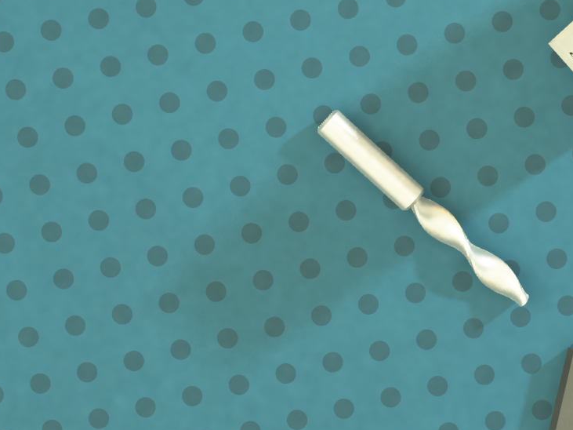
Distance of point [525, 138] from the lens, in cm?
roughly 39.3 cm
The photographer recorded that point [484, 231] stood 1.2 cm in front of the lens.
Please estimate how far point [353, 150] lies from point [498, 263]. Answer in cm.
roughly 5.3 cm
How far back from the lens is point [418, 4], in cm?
roughly 39 cm
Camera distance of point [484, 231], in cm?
That 1.2 cm doesn't fit this picture. I'd estimate 39.4 cm.
